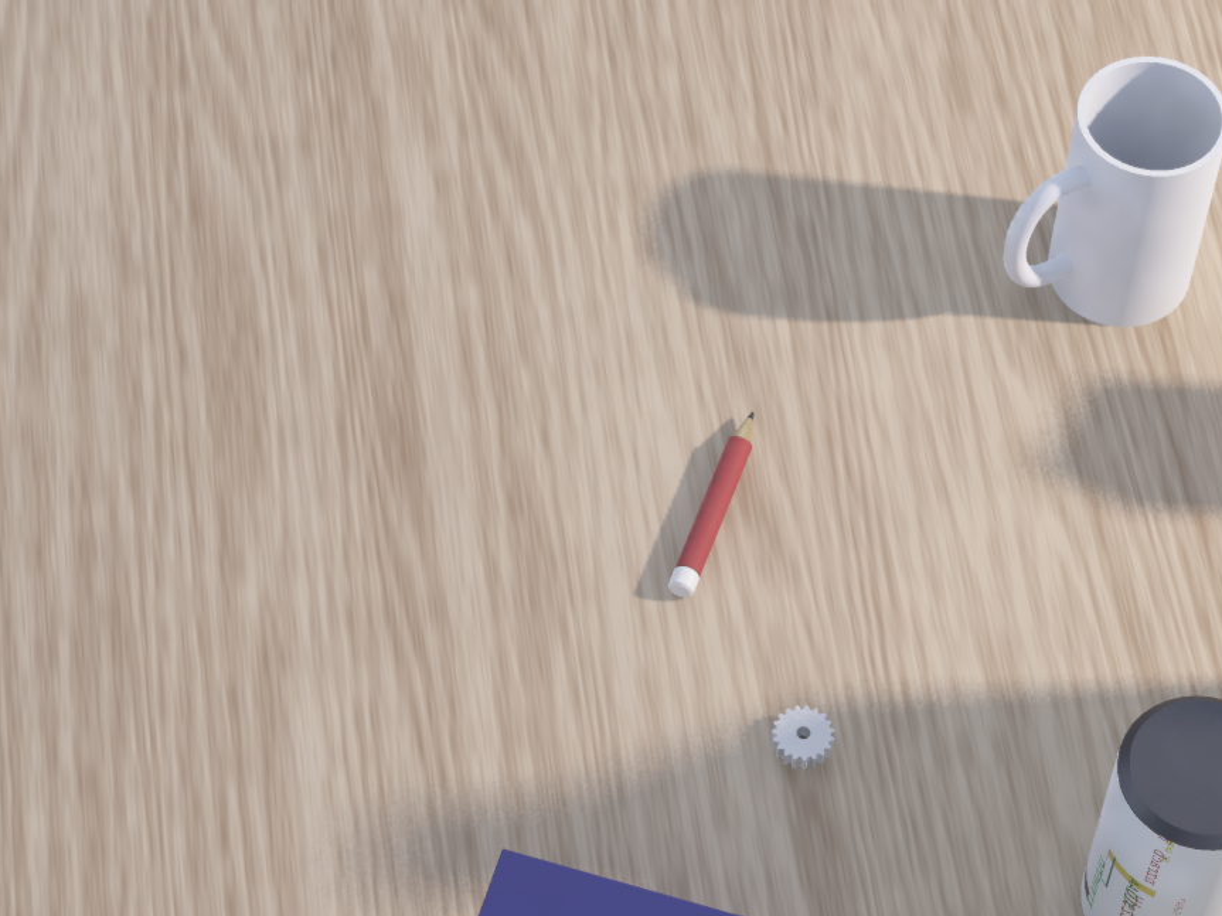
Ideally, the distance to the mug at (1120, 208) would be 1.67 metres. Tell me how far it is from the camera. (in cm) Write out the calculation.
Real size: about 12.5 cm
Opposite edges: (1072, 309), (1193, 68)
Apparent size = sqrt((1193 - 1072)^2 + (309 - 68)^2) = 270 px
Focal length: about 3420 px
Depth = focal length * real size / apparent size = 3420 * 12.5 / 270 = 158.3 cm
